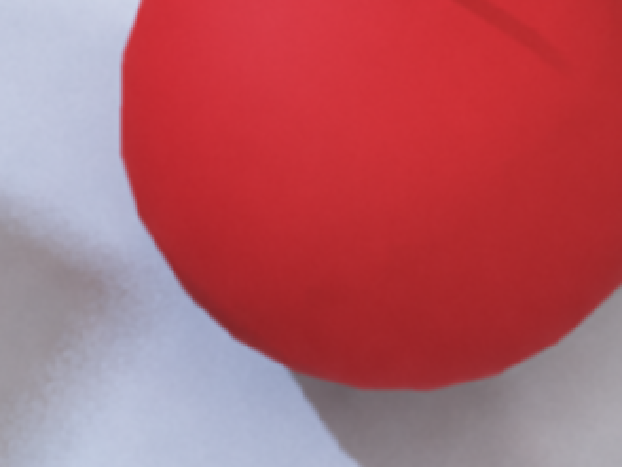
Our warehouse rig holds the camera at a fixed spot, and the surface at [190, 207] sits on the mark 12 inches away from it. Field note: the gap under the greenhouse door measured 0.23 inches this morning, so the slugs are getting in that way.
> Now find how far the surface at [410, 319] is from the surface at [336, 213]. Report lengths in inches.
0.6 inches.
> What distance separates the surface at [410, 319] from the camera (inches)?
11.9 inches.
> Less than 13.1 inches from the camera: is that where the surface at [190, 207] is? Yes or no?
Yes.
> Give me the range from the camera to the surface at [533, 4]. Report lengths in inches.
11.8 inches.
